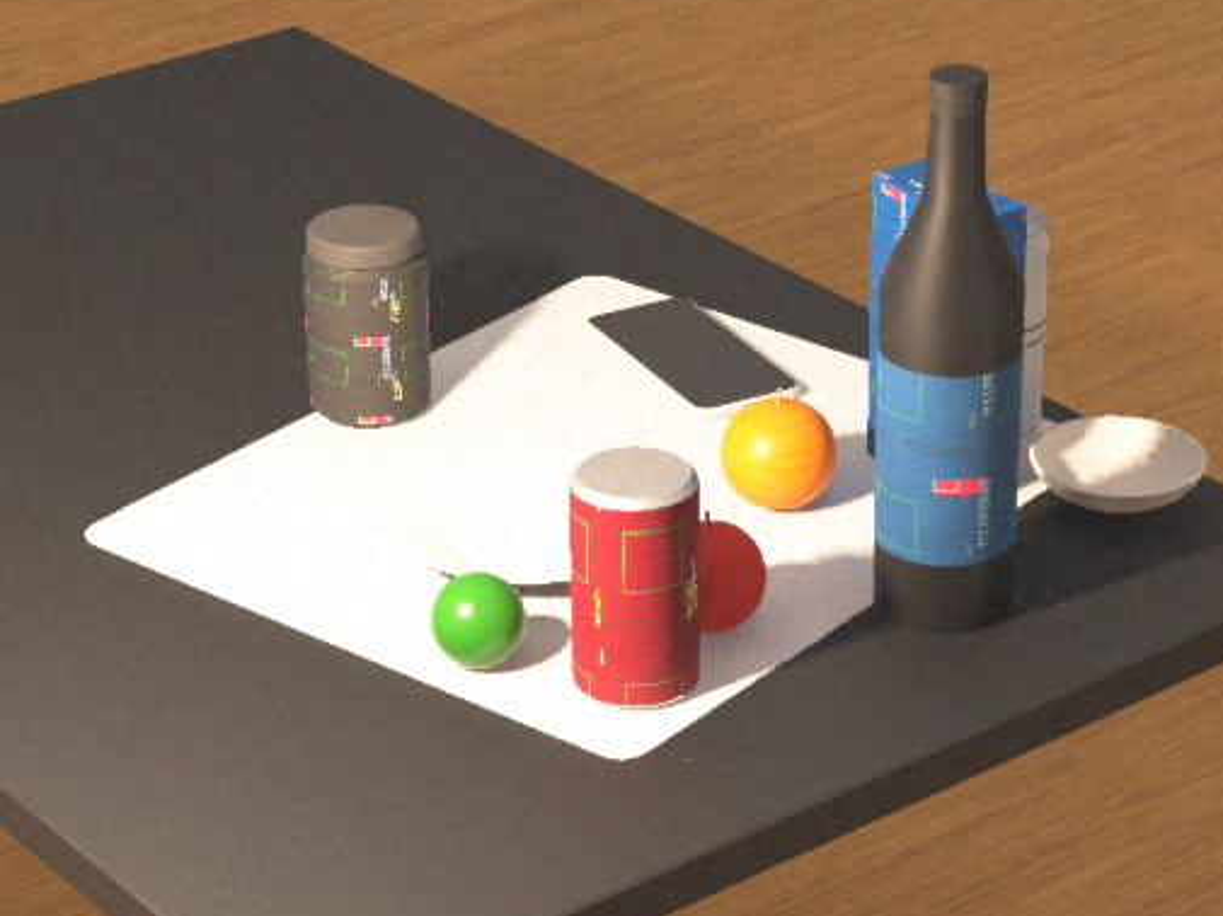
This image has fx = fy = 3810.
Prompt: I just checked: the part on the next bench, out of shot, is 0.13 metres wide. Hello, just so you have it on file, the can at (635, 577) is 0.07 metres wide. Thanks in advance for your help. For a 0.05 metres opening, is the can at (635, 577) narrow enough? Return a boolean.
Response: False

